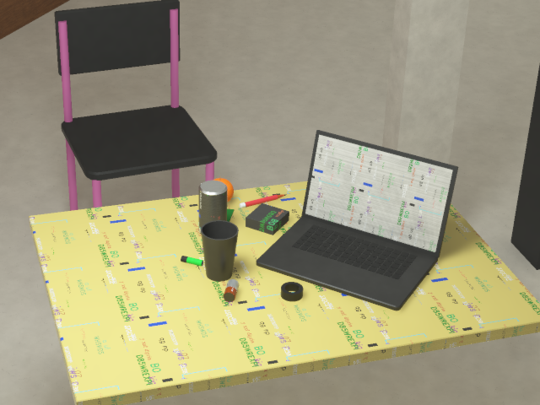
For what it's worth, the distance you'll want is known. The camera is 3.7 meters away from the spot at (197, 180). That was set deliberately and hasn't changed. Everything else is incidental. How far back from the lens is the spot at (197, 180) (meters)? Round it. 3.7
